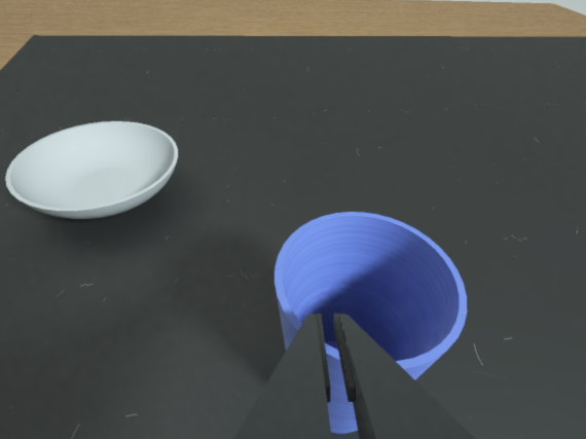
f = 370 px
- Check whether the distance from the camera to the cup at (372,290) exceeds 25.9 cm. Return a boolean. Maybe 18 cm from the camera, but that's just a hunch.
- false
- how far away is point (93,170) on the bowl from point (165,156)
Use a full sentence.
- The Euclidean distance from point (93,170) on the bowl to point (165,156) measures 7 cm.
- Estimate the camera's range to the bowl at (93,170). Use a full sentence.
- Measured from the camera, the bowl at (93,170) is 35.4 cm away.
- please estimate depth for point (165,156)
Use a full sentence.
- The scene depth at point (165,156) is 35.1 cm.
